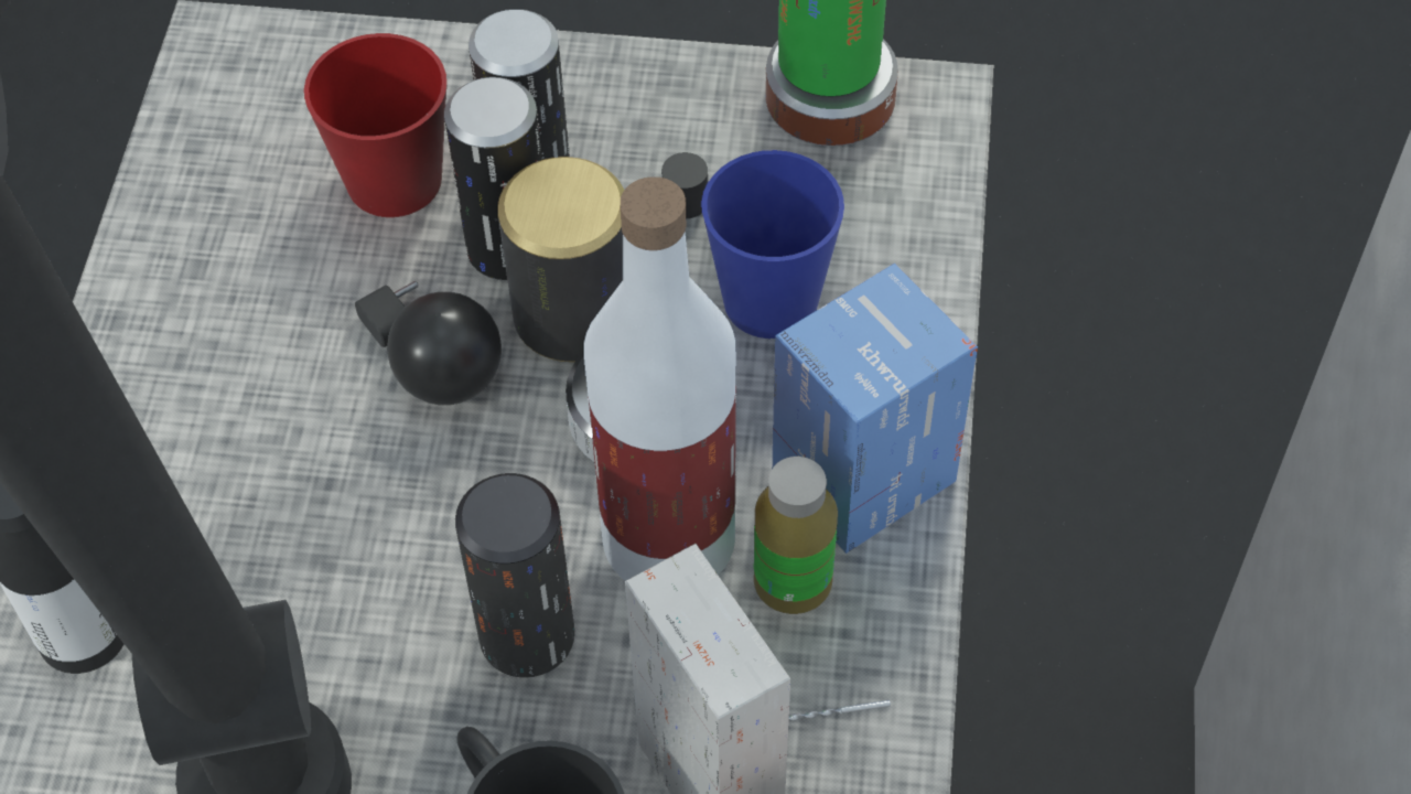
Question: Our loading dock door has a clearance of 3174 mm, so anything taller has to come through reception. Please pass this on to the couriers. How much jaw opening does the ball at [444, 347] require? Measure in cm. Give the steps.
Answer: Distance: about 126.3 cm
Edge pixels: (404, 307), (484, 388)
Size in the image = sqrt((484 - 404)^2 + (388 - 307)^2) = 114 px
Focal length: about 2180 px
Real size = distance * size in the image / focal length = 126.3 * 114 / 2180 = 6.6 cm
